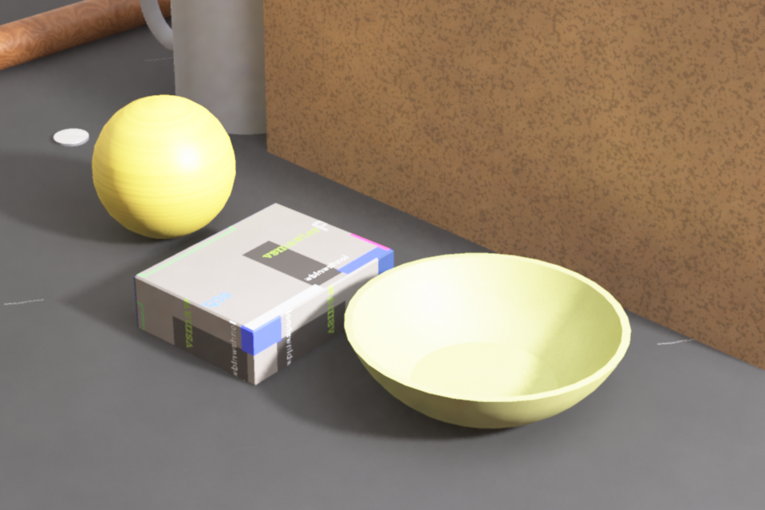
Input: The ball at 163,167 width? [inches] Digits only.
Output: 2.6
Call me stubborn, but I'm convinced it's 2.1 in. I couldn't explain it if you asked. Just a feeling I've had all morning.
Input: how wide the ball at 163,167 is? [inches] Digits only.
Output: 2.6
